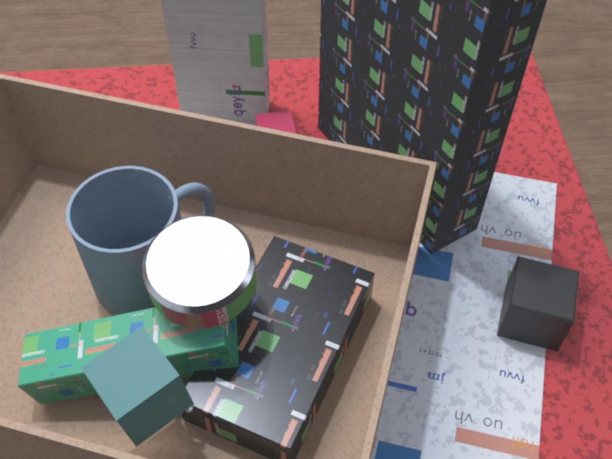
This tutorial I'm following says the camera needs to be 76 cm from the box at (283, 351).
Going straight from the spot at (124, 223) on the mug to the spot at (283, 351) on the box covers 20 cm.
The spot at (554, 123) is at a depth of 83 cm.
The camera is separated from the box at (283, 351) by 61 cm.
